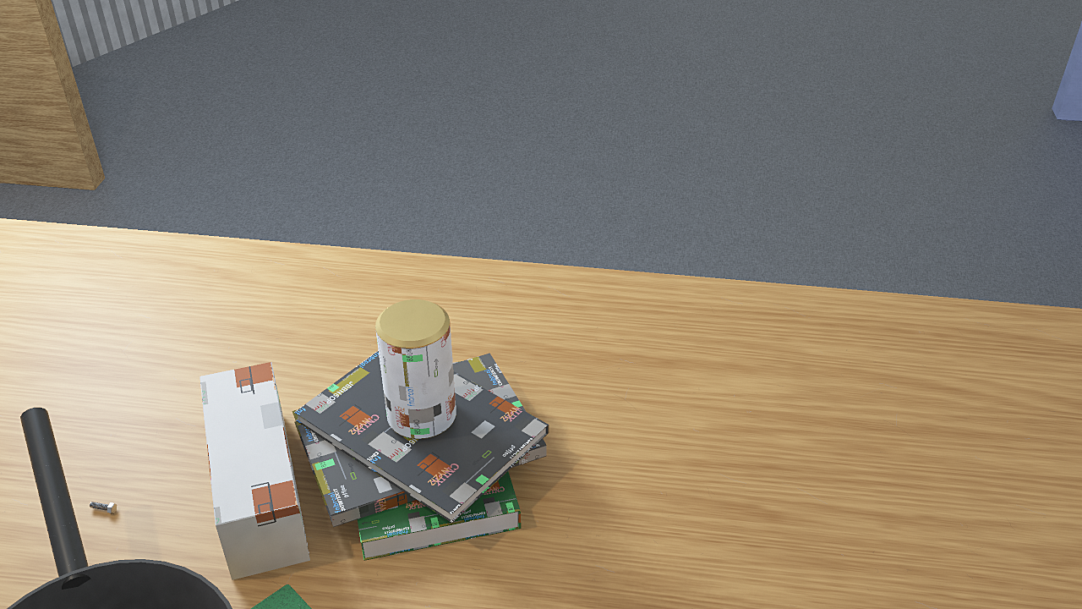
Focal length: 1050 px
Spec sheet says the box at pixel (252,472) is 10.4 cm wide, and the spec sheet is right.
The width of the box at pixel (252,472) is 10.4 cm.
